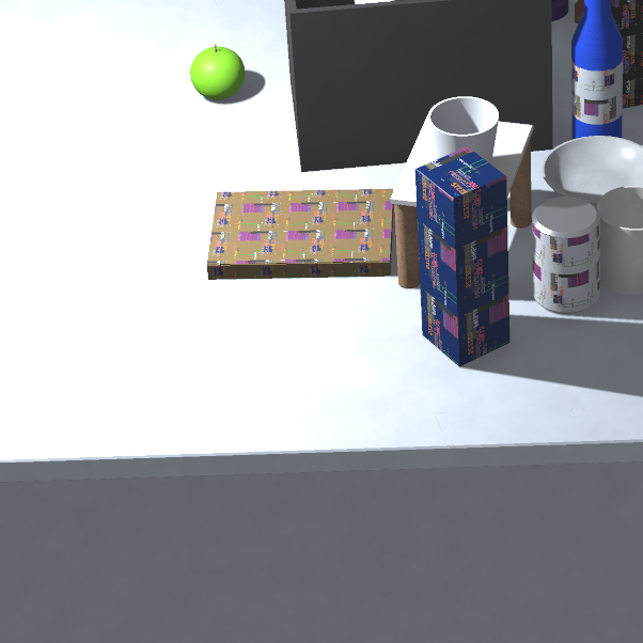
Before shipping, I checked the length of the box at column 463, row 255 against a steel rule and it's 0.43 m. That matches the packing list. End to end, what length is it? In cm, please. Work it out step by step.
Actual size ~ 43.0 cm, as given
No estimate is needed, so the answer is 43.0 cm.
